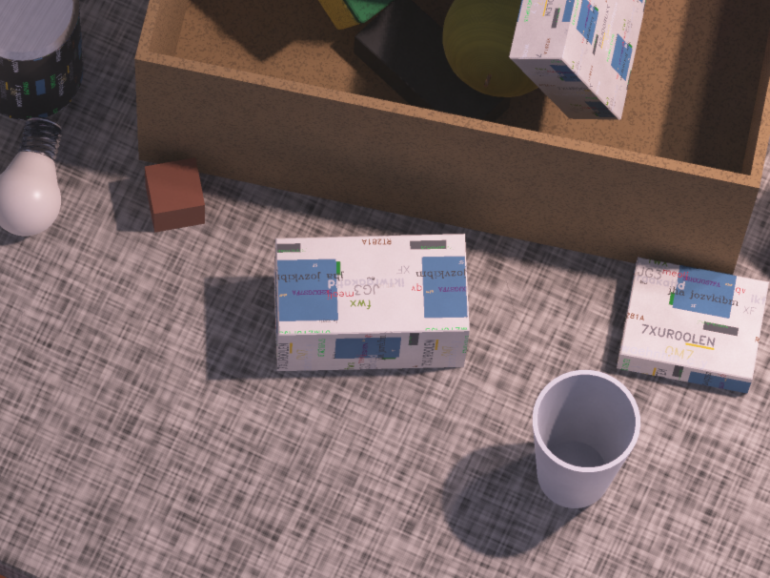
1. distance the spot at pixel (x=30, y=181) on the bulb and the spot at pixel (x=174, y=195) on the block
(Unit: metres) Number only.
0.1
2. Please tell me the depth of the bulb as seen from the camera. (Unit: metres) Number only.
2.96
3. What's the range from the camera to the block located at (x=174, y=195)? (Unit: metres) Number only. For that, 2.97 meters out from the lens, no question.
2.97
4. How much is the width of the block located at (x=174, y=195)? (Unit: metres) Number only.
0.04
